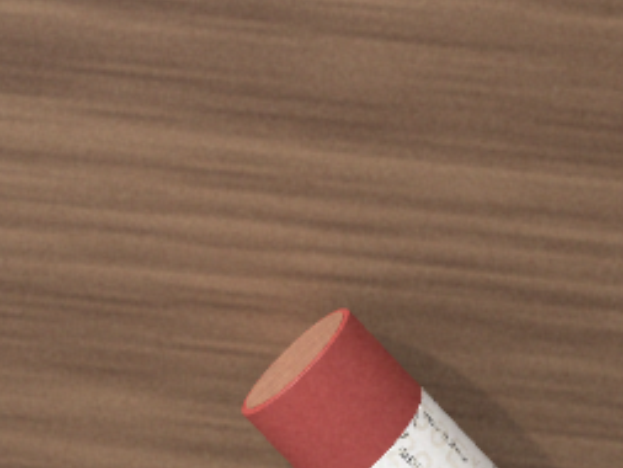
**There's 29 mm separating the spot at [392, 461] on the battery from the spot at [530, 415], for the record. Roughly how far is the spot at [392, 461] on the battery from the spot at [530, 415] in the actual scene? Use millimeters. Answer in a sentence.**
I get 29 mm.

